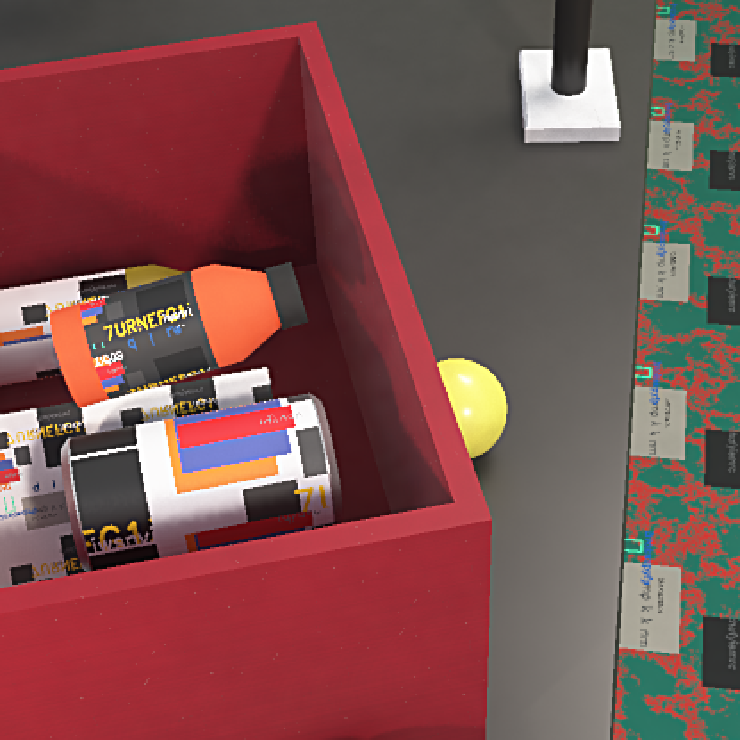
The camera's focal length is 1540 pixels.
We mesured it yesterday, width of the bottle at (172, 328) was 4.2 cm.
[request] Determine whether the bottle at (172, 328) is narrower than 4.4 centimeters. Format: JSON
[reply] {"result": true}
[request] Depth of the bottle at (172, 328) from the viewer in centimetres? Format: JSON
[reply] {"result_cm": 64}
